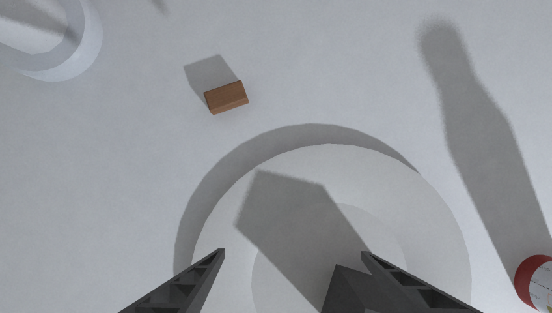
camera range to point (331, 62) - 0.255 m
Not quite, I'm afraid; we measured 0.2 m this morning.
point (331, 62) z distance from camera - 0.2 m
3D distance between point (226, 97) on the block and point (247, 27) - 0.06 m
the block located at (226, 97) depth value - 0.182 m
